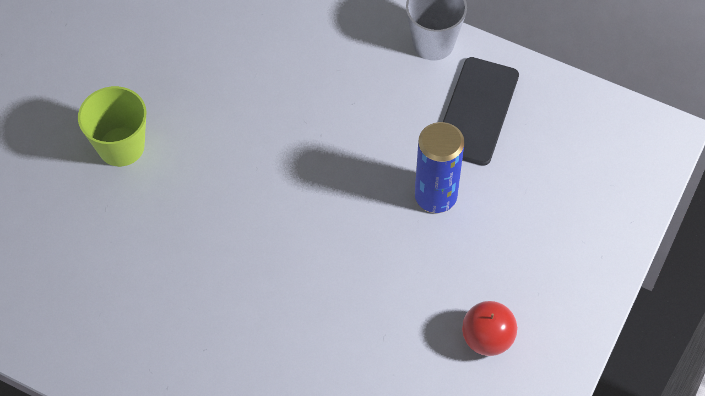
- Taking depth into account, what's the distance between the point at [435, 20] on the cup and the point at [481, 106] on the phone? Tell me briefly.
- Straight line: 0.14 metres.
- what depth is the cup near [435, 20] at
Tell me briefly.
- 1.83 metres from the camera.
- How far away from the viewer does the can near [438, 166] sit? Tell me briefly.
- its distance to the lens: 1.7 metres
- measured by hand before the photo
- 1.7 metres.
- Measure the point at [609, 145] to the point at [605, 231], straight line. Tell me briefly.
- 0.13 metres
